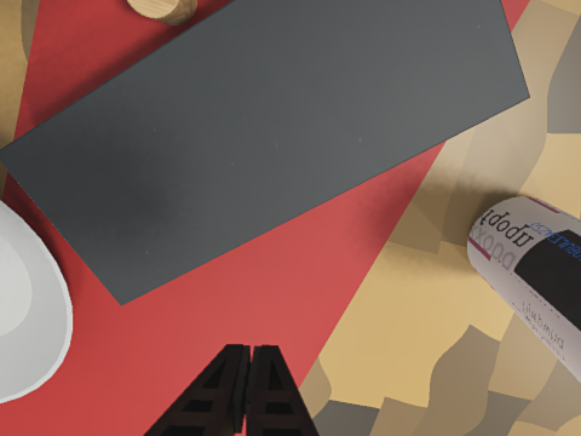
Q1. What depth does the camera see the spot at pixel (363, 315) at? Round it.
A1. 0.24 meters

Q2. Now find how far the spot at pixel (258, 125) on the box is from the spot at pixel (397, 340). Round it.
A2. 0.17 meters

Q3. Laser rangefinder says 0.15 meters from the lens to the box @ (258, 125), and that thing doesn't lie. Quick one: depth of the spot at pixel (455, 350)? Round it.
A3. 0.23 meters

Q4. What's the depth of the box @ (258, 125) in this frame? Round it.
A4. 0.15 meters

